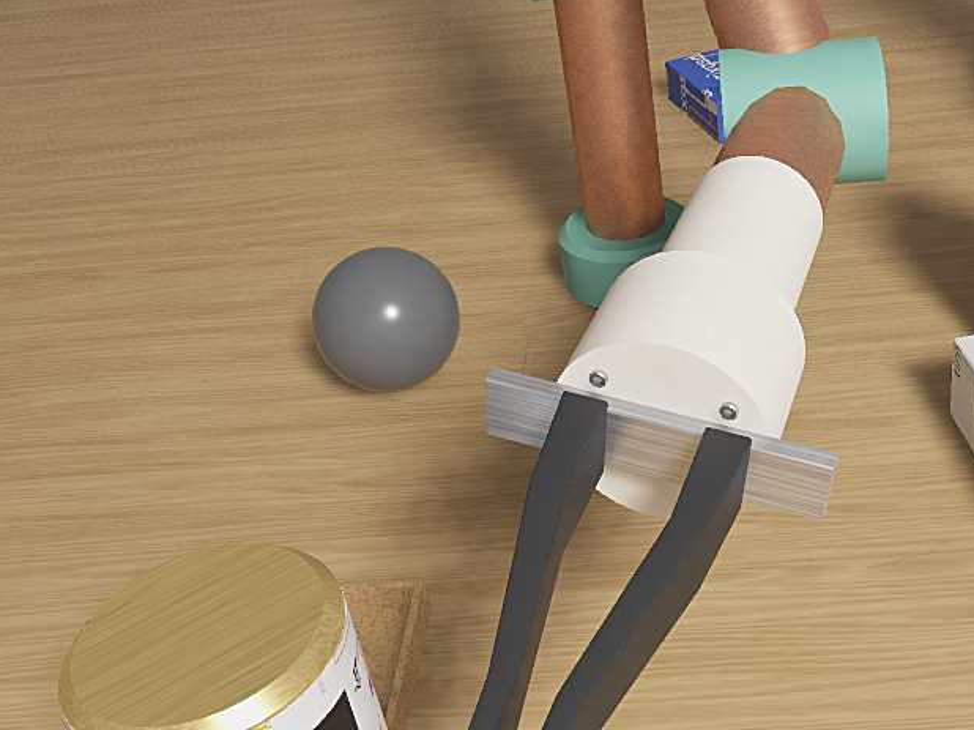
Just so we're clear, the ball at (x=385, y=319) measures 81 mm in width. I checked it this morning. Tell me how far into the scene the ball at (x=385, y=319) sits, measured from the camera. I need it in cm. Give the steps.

Real size = 8.1 cm, as given
Opposite edges: (312, 319), (459, 319)
Apparent size = 459 - 312 = 147 px
Focal length: about 1250 px
Depth = focal length * real size / apparent size = 1250 * 8.1 / 147 = 68.9 cm
